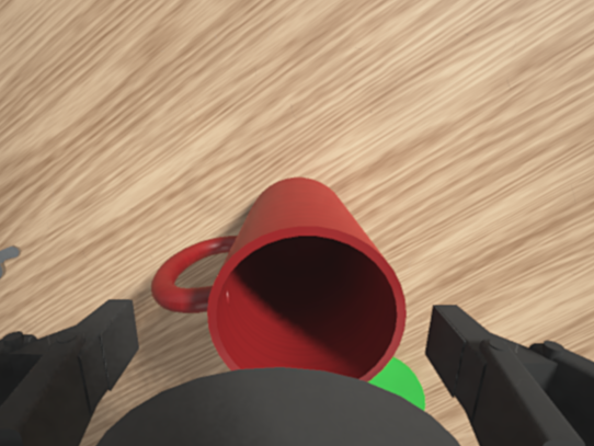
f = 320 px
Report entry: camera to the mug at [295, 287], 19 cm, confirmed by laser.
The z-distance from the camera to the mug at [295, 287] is 19 cm.
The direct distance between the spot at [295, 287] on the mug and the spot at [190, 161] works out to 10 cm.
